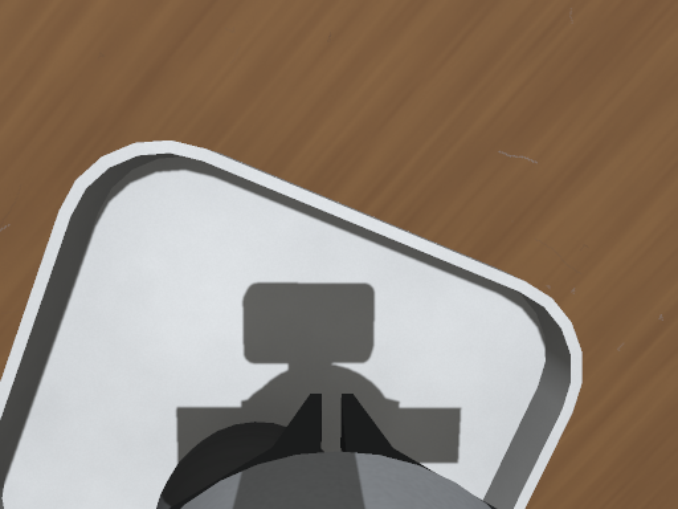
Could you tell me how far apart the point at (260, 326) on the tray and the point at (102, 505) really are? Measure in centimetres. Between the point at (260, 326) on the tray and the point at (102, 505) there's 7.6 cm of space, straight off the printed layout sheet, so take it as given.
7.6 cm
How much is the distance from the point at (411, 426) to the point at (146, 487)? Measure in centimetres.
roughly 8.5 cm
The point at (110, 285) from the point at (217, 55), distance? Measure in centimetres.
roughly 7.3 cm
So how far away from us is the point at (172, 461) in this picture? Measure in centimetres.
roughly 15.5 cm
